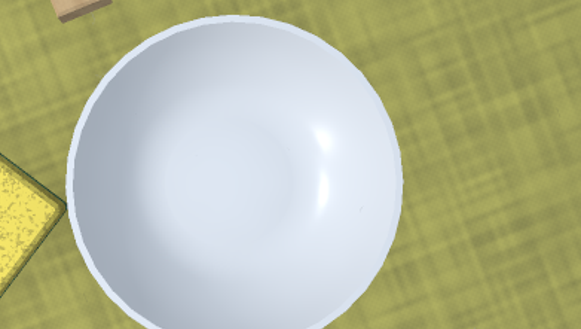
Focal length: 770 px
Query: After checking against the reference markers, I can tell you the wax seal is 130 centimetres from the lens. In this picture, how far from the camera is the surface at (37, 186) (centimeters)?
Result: The surface at (37, 186) has a depth from the camera of 33.8 centimetres.
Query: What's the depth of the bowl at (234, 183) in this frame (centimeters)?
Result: Along the camera's viewing axis, the bowl at (234, 183) is 36.5 centimetres out.
